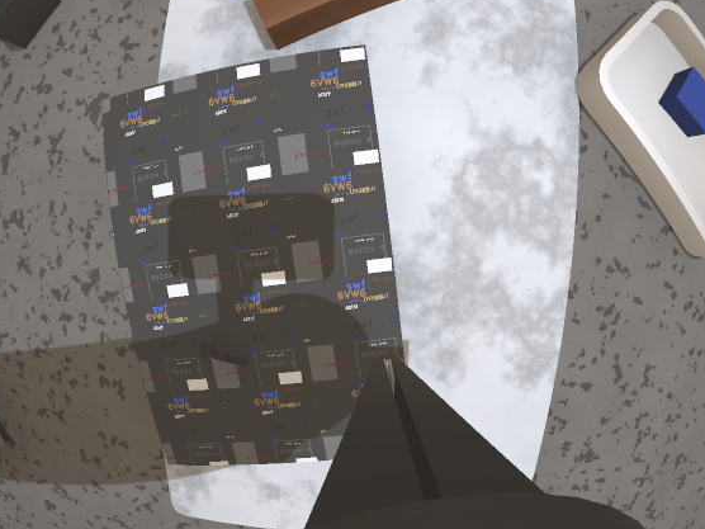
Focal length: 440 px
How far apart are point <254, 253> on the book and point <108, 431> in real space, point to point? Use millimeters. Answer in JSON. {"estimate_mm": 173}
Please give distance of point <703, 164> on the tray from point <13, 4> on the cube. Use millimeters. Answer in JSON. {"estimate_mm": 450}
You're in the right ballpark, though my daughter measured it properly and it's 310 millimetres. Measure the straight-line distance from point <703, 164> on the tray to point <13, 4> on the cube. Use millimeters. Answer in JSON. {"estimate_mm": 310}
